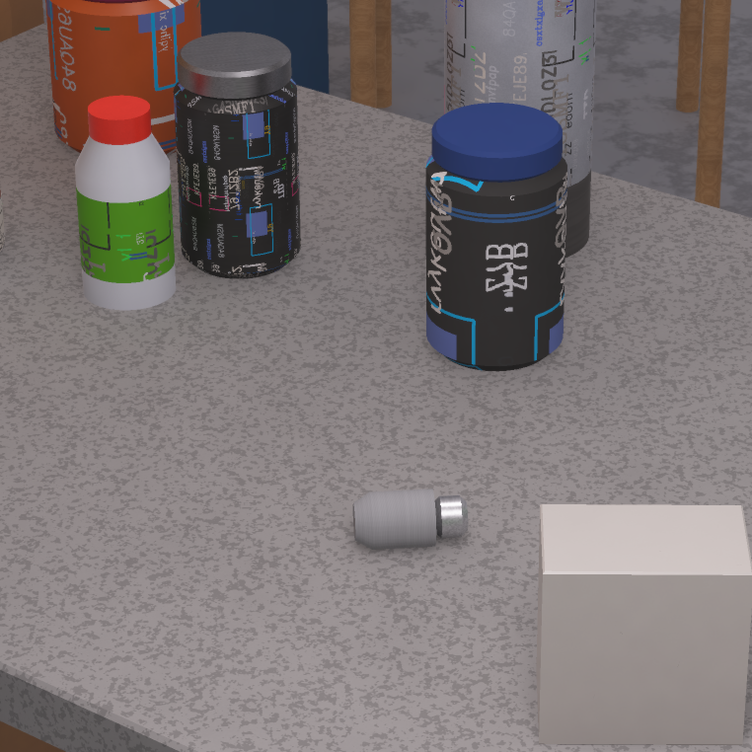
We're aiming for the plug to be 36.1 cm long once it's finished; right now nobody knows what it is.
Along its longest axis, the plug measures 4.8 cm.
